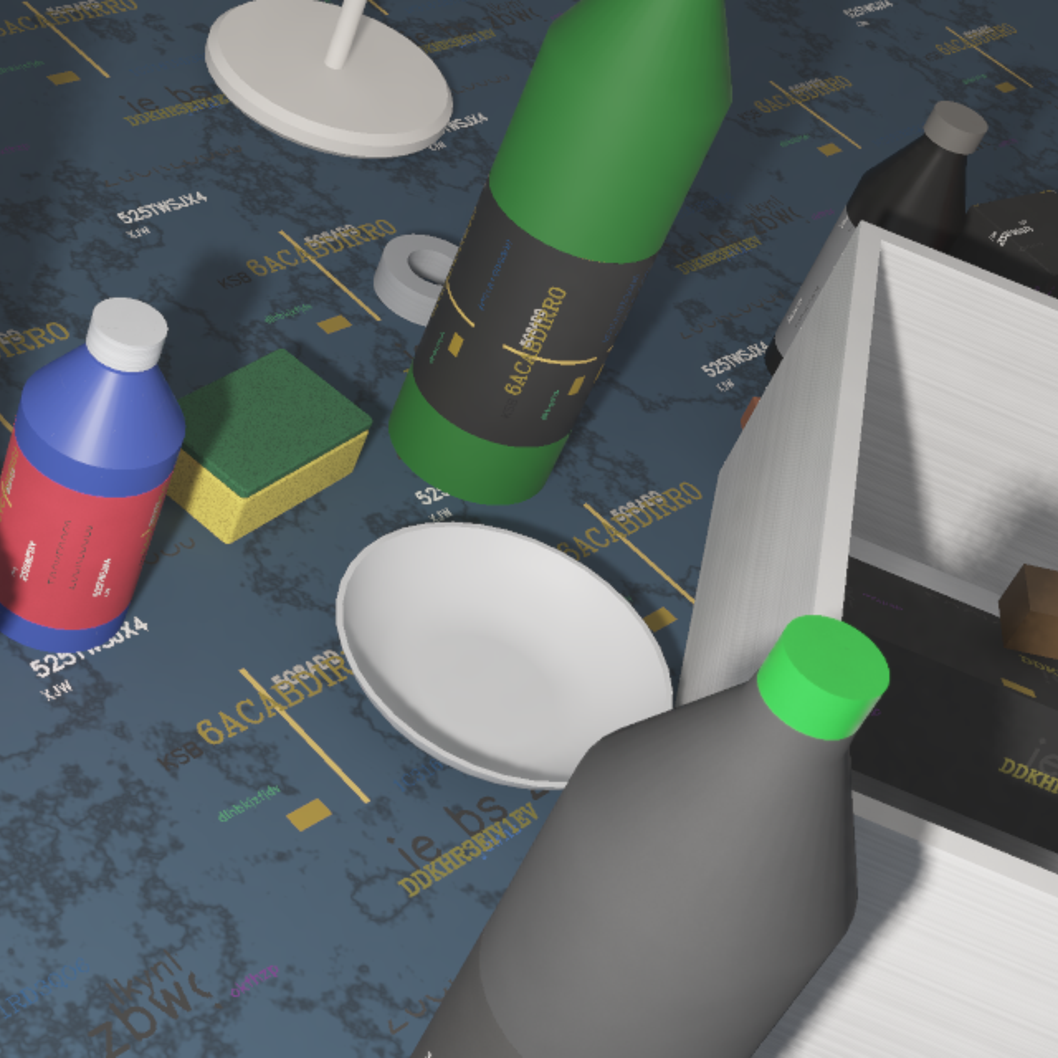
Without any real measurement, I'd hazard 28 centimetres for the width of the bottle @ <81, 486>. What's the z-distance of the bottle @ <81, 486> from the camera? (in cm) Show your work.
True size: about 6.7 cm
Edge pixels: (6, 450), (164, 498)
Size in the image = sqrt((164 - 6)^2 + (498 - 450)^2) = 165 px
Focal length: about 2090 px
Depth = focal length * true size / size in the image = 2090 * 6.7 / 165 = 84.9 cm
